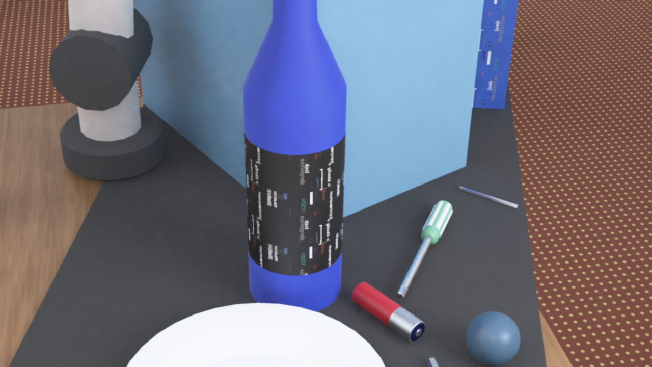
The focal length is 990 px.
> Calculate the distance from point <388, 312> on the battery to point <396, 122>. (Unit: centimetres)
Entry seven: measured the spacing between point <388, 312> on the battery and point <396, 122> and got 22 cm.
22 cm
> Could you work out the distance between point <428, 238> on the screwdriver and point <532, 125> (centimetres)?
~211.5 cm
